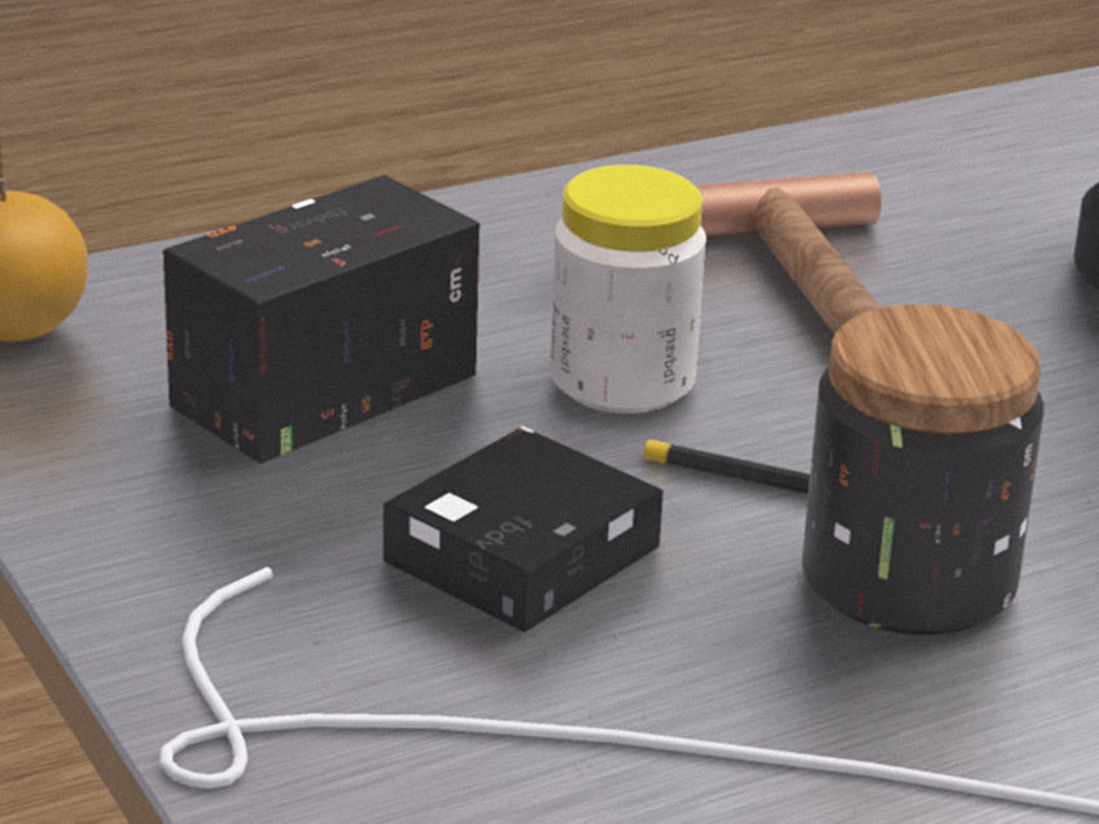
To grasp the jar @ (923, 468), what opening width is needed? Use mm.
Approximately 83 mm.
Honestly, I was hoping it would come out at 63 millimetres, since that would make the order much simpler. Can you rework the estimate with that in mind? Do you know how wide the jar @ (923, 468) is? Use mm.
Approximately 83 mm.
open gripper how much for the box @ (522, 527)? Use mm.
Approximately 85 mm.
